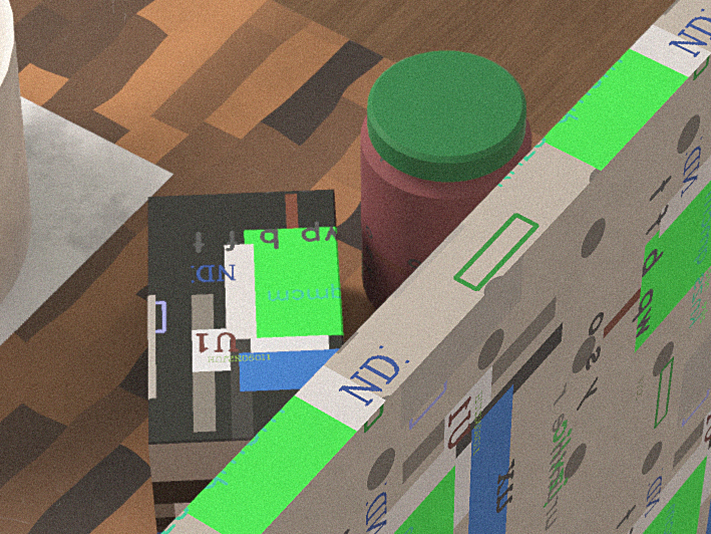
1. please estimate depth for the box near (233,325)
1152 mm
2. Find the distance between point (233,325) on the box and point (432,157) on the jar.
106 mm
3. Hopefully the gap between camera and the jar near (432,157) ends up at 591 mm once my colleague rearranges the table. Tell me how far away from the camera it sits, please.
1145 mm
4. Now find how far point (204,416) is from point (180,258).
85 mm
